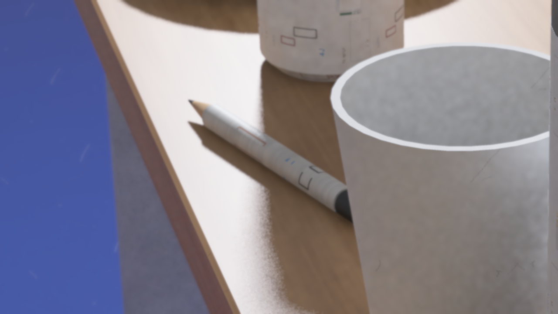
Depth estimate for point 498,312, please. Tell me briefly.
Roughly 76 centimetres from the viewpoint.
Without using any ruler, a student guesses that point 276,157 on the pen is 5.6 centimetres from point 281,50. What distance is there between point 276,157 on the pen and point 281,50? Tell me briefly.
Just about 9.5 centimetres.
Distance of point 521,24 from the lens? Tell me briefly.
Maybe 105.7 centimetres.
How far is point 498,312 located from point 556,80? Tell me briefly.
Estimated: 11.7 centimetres.
